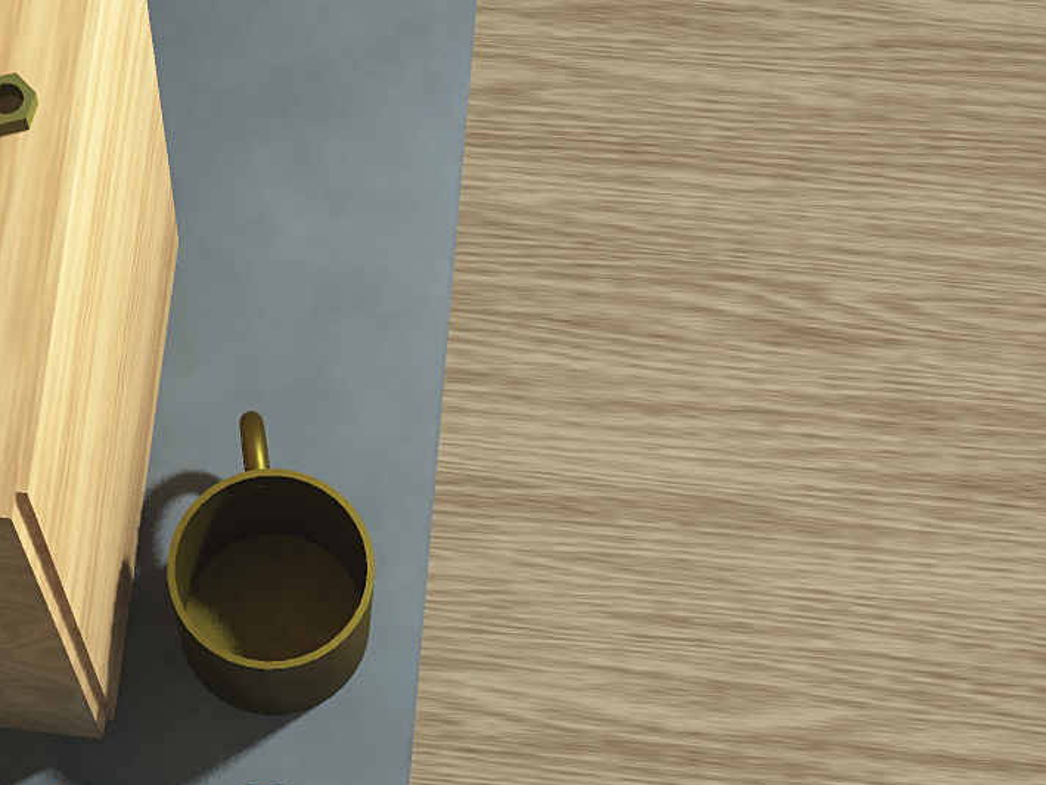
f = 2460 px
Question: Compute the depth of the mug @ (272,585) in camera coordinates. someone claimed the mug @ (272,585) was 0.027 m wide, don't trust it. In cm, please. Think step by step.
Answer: Actual size: about 8.9 cm
Edge pixels: (181, 522), (367, 632)
Apparent size = sqrt((367 - 181)^2 + (632 - 522)^2) = 216 px
Distance from the camera = focal length * actual size / apparent size = 2460 * 8.9 / 216 = 101.4 cm
